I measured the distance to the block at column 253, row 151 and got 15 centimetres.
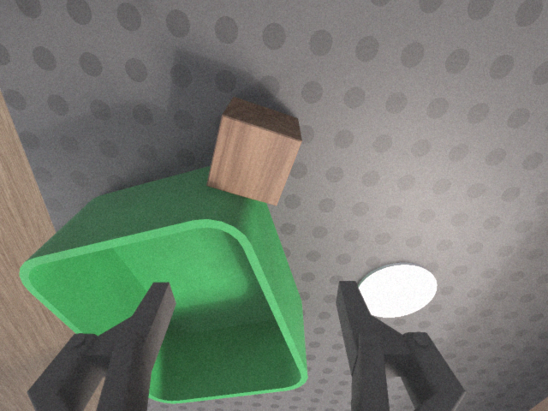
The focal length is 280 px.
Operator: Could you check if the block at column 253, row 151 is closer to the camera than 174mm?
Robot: Yes.
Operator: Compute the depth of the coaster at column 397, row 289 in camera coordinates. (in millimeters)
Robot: 264mm.
